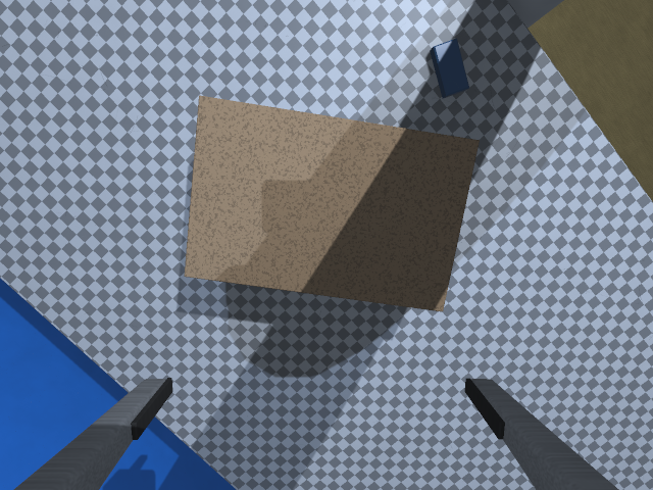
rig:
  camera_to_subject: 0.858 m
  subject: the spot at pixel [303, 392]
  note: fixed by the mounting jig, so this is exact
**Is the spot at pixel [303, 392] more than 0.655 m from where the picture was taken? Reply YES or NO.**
YES

